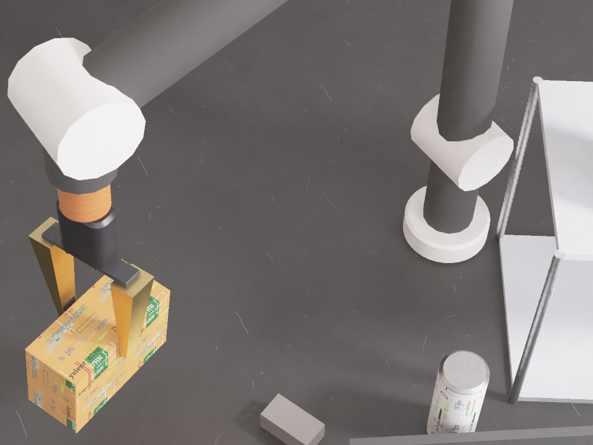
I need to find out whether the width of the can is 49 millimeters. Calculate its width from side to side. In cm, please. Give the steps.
Depth: about 126.3 cm
Edge pixels: (434, 389), (483, 400)
Apparent span = sqrt((483 - 434)^2 + (400 - 389)^2) = 50 px
Focal length: about 1210 px
Real span = depth * apparent span / focal length = 126.3 * 50 / 1210 = 5.2 cm
